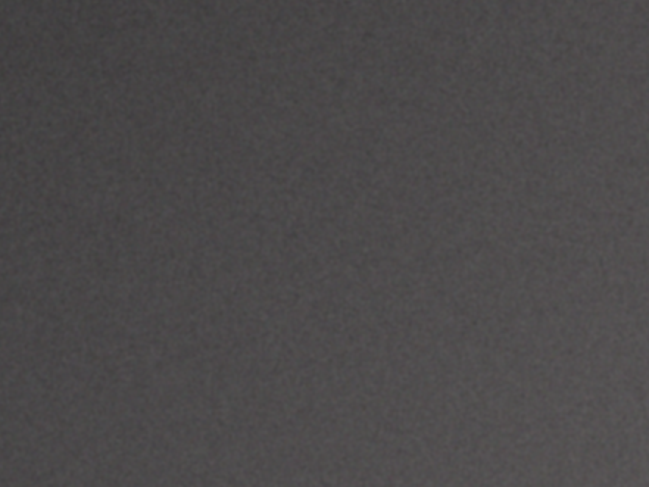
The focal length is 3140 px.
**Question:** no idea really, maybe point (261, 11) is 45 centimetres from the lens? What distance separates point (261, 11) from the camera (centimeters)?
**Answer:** 39.1

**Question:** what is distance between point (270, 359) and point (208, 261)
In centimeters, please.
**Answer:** 1.7

